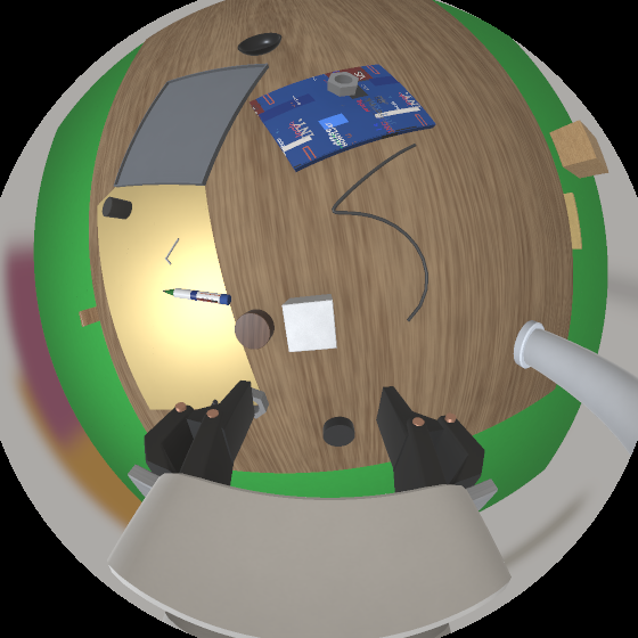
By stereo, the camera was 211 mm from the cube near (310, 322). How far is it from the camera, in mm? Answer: 211
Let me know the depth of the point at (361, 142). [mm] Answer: 199
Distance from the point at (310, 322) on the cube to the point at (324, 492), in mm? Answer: 2076
